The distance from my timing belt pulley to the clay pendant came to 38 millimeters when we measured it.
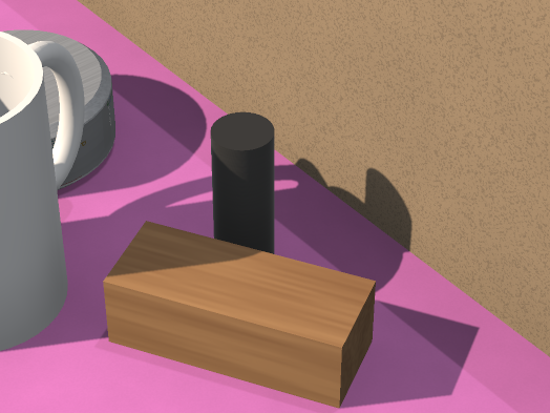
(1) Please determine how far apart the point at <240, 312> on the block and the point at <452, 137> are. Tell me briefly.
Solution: Roughly 103 millimeters in a straight line.
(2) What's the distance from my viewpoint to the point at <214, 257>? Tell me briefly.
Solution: Somewhere near 570 millimeters.
